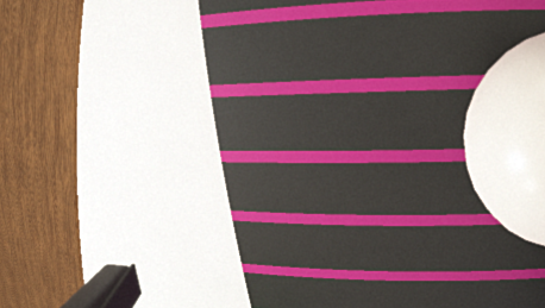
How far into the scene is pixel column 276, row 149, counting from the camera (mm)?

193

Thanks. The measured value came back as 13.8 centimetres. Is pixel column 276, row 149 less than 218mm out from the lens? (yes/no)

yes

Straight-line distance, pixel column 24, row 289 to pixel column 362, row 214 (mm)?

1326

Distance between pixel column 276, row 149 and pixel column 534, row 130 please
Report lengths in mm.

78

